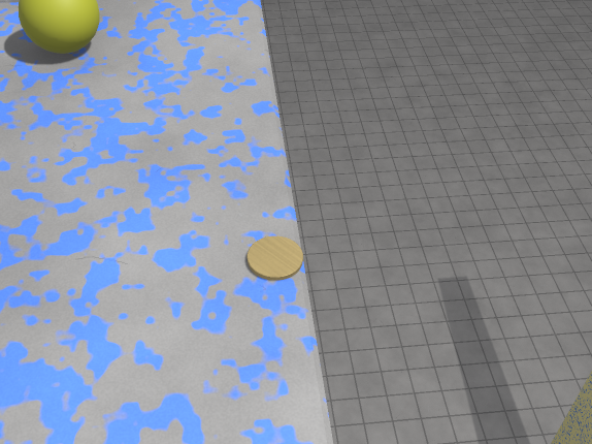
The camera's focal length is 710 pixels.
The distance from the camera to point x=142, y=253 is 24 cm.
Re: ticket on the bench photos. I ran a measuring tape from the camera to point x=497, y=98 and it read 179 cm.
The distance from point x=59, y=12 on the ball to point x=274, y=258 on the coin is 16 cm.
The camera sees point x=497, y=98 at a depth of 179 cm.
